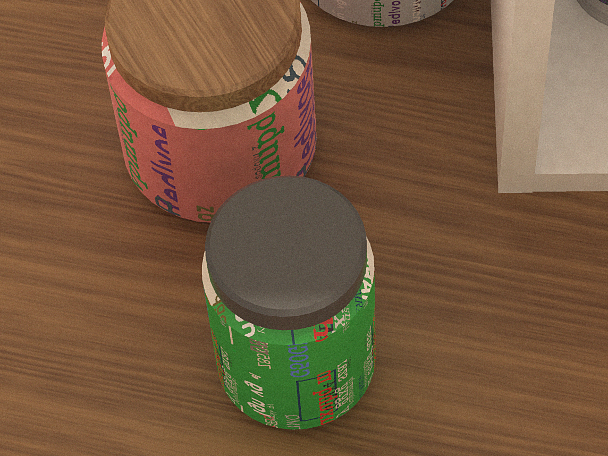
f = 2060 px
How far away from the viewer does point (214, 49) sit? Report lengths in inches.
32.4 inches, roughly.
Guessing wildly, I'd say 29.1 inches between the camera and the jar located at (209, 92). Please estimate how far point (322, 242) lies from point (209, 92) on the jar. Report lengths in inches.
~3.3 inches
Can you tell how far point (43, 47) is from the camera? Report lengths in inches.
About 37.4 inches from the camera.
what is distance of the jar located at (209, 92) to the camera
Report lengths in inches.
32 inches.
